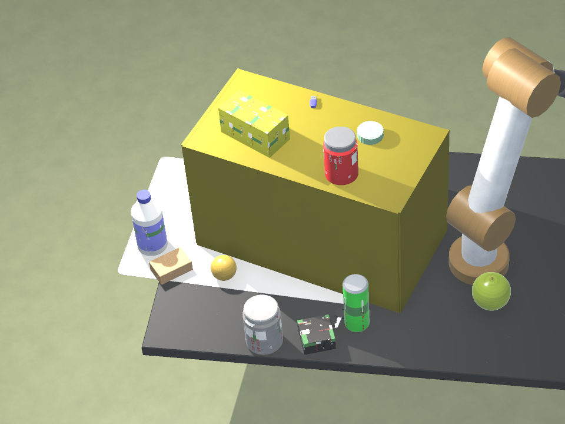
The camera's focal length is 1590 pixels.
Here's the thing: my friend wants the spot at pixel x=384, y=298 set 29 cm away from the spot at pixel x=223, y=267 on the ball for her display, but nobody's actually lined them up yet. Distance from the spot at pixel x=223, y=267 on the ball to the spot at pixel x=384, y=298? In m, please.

0.36 m

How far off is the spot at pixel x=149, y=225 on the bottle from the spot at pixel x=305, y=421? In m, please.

0.84 m

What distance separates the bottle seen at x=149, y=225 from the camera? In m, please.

3.48 m

